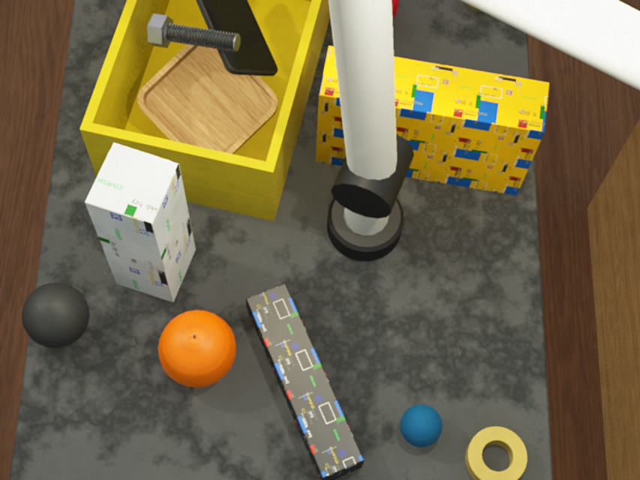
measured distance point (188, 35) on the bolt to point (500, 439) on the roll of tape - 53.2 cm
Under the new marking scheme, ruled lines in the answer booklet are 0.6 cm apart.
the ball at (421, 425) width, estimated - 4.2 cm
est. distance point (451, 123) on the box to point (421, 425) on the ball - 30.6 cm
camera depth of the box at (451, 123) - 113.1 cm
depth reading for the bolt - 117.8 cm
